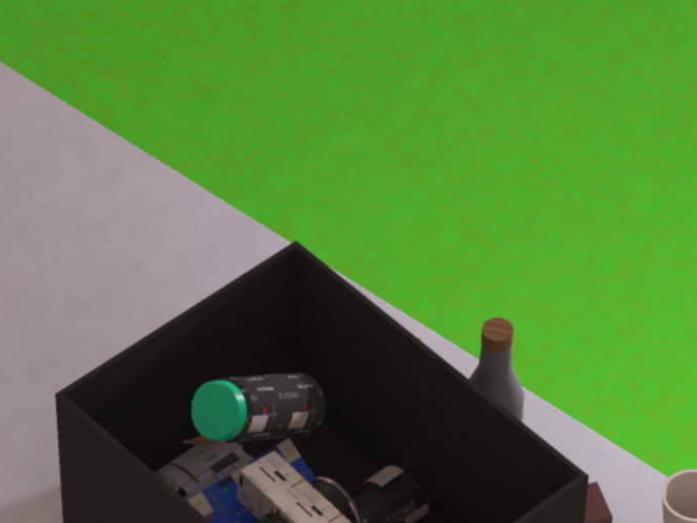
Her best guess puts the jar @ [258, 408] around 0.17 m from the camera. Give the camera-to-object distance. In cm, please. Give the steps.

Real span: about 5.8 cm
Opposite edges: (255, 376), (260, 439)
Span in pixels = sqrt((260 - 255)^2 + (439 - 376)^2) = 63 px
Focal length: about 3730 px
Depth = focal length * real span / span in pixels = 3730 * 5.8 / 63 = 343.4 cm
